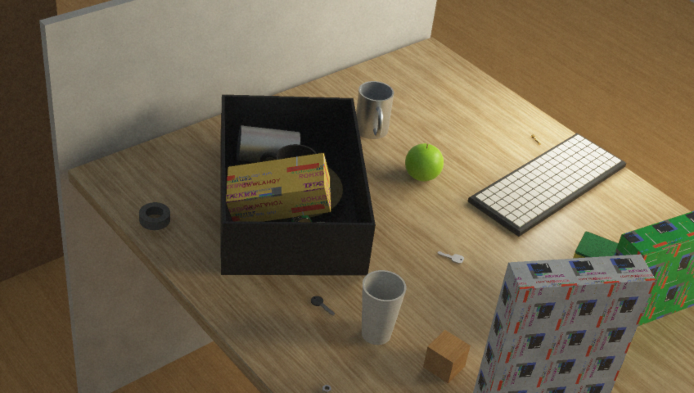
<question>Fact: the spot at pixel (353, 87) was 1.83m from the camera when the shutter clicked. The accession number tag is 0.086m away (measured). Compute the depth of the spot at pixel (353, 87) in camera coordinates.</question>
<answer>1.83m</answer>
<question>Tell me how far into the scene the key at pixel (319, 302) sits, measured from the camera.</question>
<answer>1.41m</answer>
